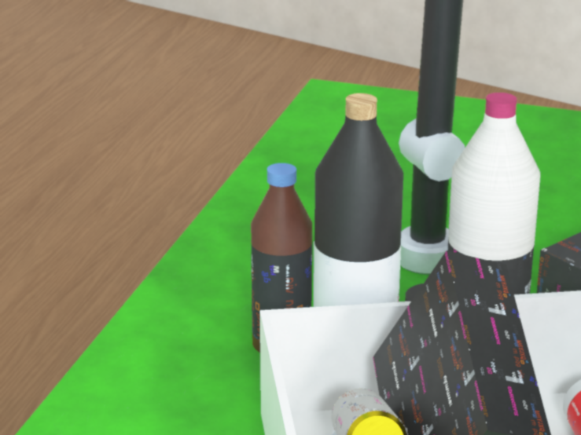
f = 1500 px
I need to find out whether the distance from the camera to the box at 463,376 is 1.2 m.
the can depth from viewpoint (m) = 1.26
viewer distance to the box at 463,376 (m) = 1.28
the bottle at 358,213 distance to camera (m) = 1.46
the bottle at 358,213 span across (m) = 0.09
